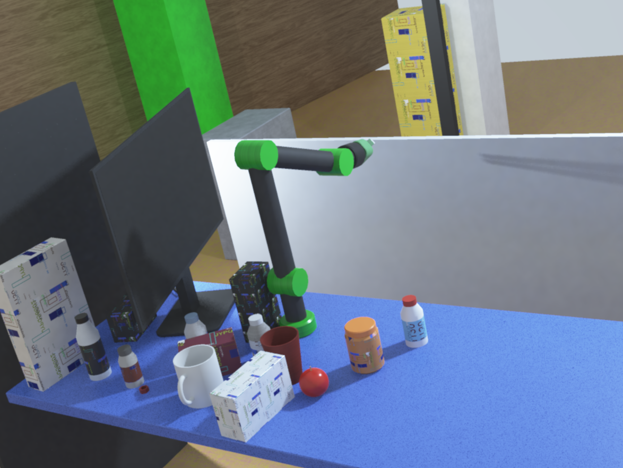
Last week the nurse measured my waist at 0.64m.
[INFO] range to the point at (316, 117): 6.08m
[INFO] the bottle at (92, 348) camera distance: 2.08m
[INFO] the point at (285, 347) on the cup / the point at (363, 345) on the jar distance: 0.16m
